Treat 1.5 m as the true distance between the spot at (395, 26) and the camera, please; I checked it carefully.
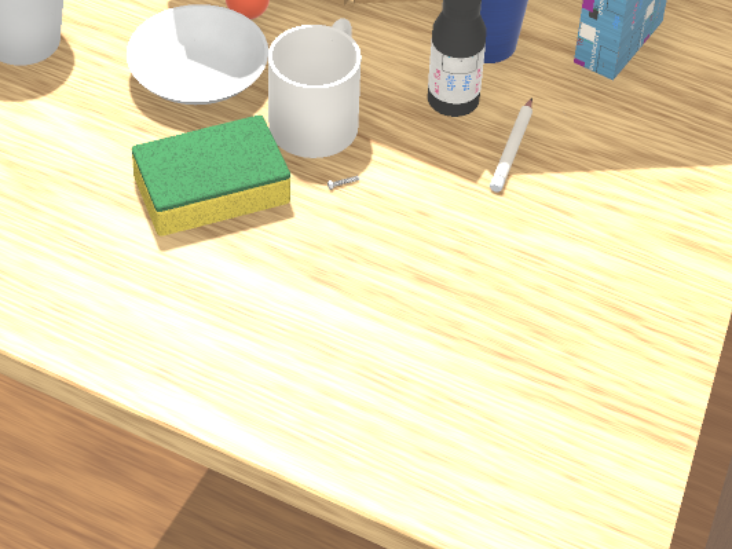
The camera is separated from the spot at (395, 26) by 1.5 m.
